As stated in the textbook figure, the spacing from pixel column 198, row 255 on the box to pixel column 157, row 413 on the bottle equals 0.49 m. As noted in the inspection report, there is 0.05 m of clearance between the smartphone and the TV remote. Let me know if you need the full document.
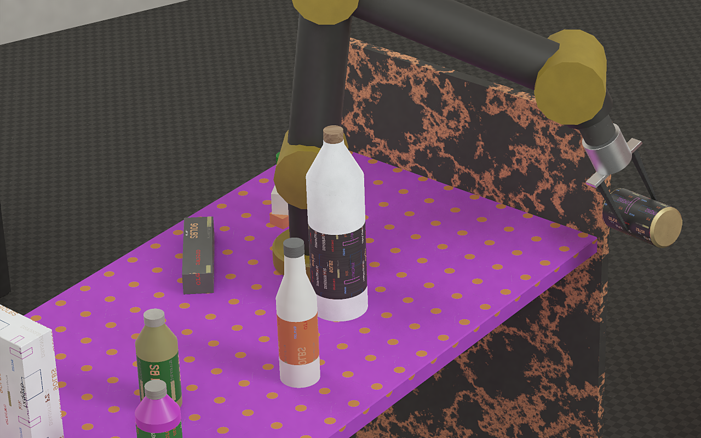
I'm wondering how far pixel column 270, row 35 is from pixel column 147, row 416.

roughly 2.73 m

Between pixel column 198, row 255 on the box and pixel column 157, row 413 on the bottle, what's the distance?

0.49 m

